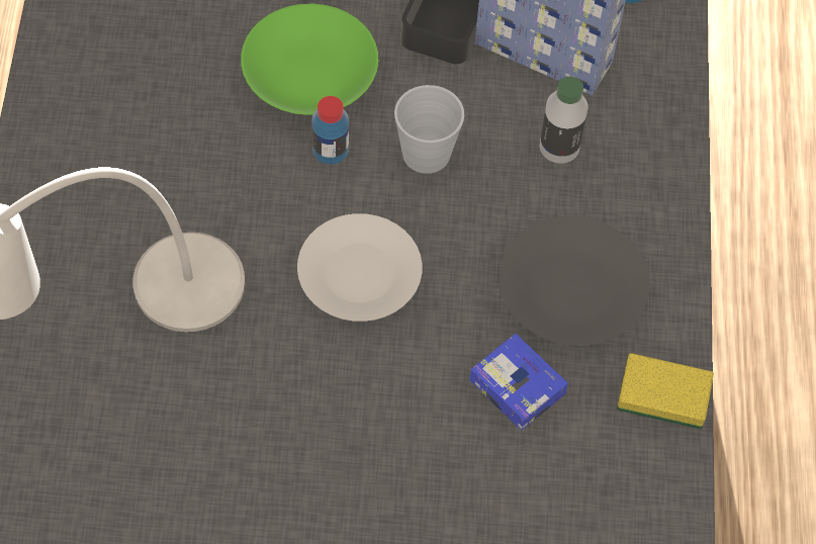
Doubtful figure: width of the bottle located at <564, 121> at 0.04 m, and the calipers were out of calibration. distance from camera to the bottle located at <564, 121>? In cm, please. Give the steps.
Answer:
Physical size ~ 4.7 cm
Endpoints: (544, 116), (584, 123)
Size in the image = sqrt((584 - 544)**2 + (123 - 116)**2) = 41 px
Focal length ~ 1890 px
Depth = focal length * physical size / size in the image = 1890 * 4.7 / 41 = 216.7 cm
